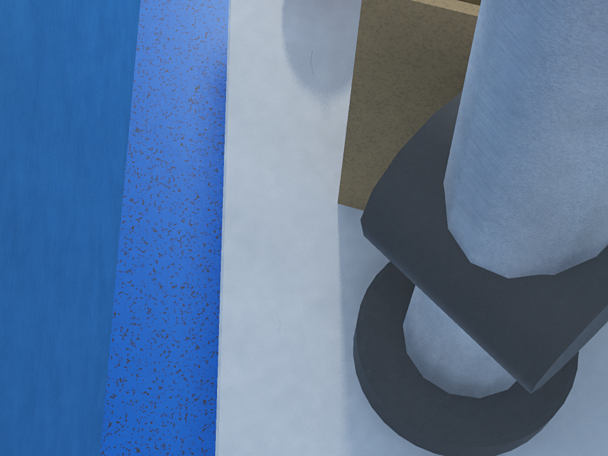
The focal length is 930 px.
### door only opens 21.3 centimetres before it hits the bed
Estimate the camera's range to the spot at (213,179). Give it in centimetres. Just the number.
149.2

